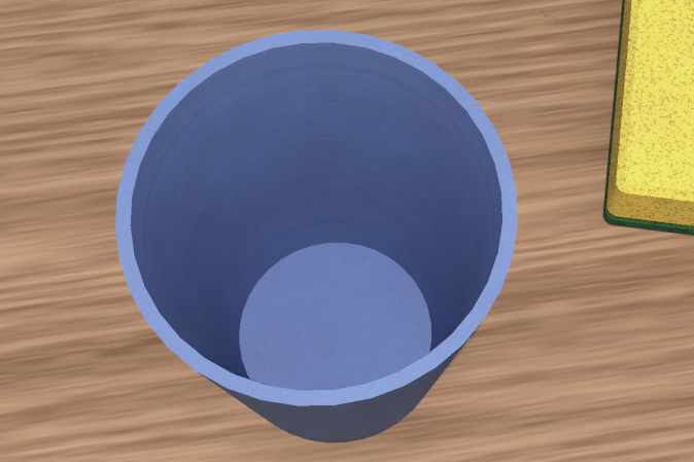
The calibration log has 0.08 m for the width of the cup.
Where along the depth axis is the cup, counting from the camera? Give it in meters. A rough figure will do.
approx. 0.38 m
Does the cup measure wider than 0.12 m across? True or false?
false
